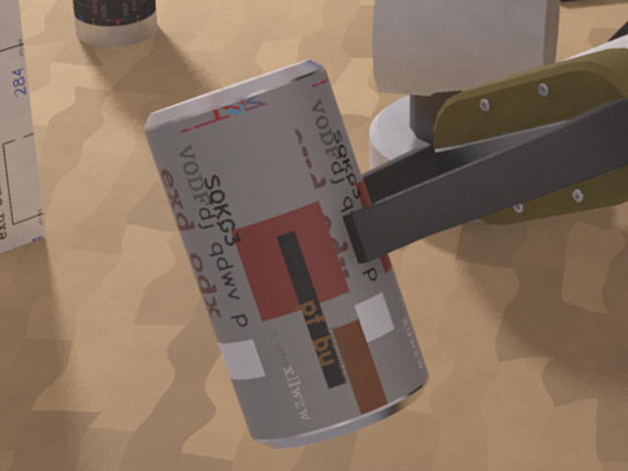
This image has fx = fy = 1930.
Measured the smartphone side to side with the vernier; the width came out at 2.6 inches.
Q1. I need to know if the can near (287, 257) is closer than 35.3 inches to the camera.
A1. Yes.

